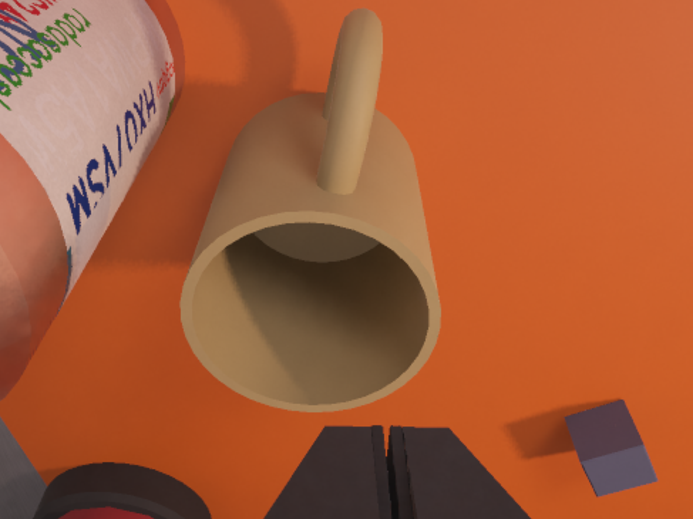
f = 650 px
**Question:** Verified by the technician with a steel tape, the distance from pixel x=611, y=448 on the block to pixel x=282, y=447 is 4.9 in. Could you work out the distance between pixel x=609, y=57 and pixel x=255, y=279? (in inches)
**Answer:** Straight line: 4.5 in.

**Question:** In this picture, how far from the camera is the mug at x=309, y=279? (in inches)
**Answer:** 7.9 in from the camera.

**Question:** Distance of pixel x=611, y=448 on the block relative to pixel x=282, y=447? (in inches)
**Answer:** The answer is 4.9 in.

